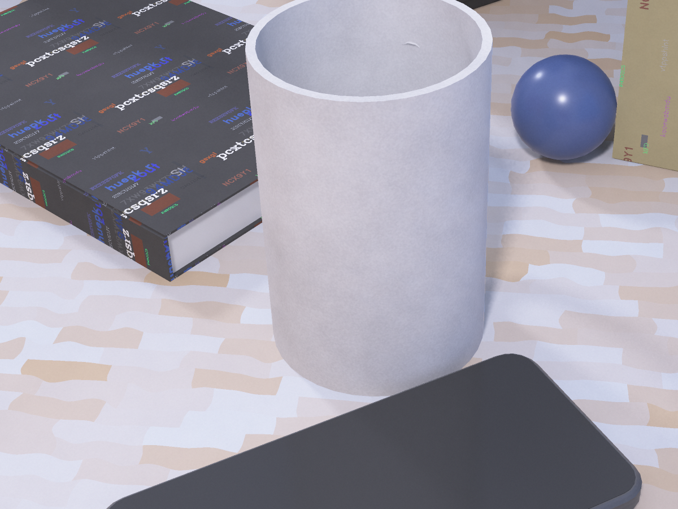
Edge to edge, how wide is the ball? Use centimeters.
That'd be about 4.2 centimetres.
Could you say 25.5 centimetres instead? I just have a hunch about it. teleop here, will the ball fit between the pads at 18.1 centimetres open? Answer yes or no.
Yes.
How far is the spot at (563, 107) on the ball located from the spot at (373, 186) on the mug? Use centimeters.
Looks like 15.6 centimetres.
